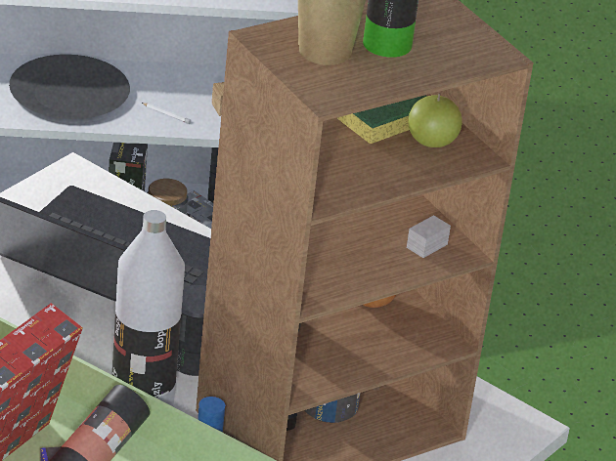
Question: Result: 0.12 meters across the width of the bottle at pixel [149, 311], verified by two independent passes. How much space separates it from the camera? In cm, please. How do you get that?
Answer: Real span = 12.0 cm (your figure)
Edge pixels: (117, 304), (181, 309)
Span in pixels = sqrt((181 - 117)**2 + (309 - 304)**2) = 64 px
Focal length ~ 2380 px
Depth = focal length * real span / span in pixels = 2380 * 12.0 / 64 = 446.2 cm
